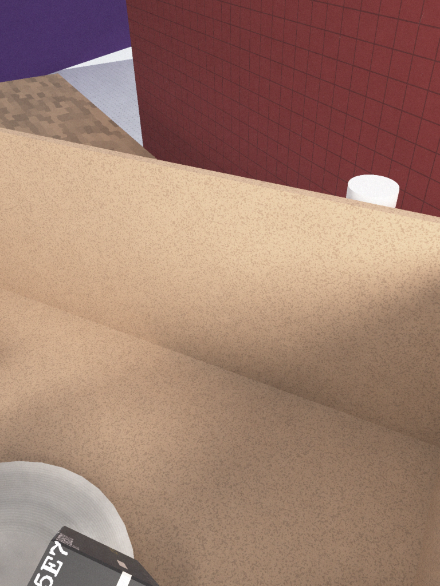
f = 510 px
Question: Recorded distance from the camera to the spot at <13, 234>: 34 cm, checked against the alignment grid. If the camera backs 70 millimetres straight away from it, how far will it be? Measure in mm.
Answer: 410

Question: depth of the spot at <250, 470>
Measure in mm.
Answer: 262

